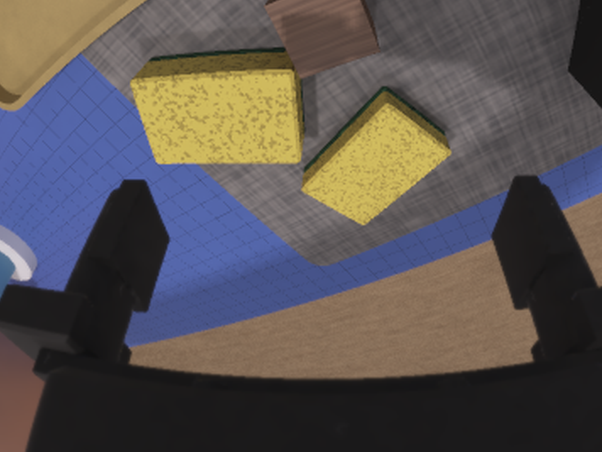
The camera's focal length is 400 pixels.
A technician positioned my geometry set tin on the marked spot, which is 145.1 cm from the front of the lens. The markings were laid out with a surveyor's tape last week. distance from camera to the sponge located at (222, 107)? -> It's about 20.8 cm away.
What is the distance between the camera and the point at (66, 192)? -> Somewhere near 32.1 cm.
